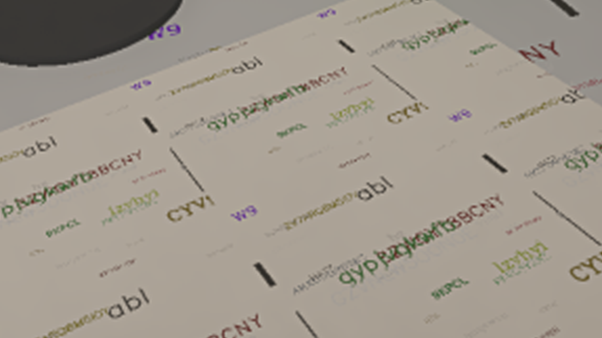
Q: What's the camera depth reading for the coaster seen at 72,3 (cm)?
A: 32.7 cm
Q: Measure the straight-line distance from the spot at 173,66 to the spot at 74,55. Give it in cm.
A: 3.7 cm
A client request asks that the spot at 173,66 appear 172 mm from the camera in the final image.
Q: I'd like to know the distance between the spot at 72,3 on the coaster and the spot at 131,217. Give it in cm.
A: 12.6 cm
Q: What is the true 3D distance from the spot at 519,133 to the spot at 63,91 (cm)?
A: 15.2 cm
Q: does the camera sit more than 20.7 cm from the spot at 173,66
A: yep
